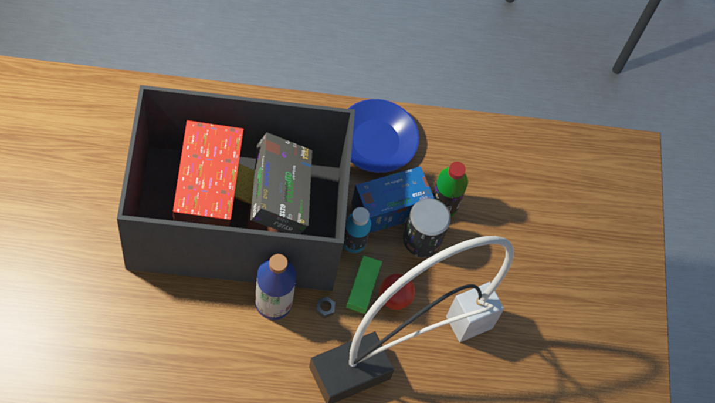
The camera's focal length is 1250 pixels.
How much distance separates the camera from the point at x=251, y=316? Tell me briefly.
226 cm or so.
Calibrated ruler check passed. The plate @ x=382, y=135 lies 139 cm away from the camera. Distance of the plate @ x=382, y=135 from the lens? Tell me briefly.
139 cm.
